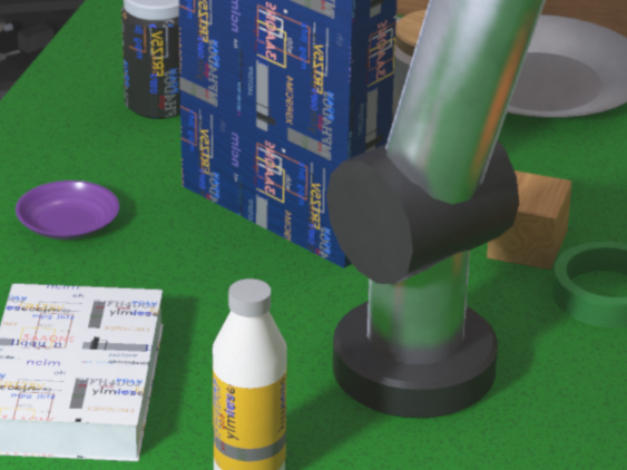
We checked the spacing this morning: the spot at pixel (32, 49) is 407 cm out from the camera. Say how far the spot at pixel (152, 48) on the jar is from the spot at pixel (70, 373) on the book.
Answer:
Roughly 46 cm.
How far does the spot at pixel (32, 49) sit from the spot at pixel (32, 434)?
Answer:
Roughly 245 cm.
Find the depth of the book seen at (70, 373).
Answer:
Roughly 173 cm.
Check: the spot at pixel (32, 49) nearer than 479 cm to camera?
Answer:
Yes.
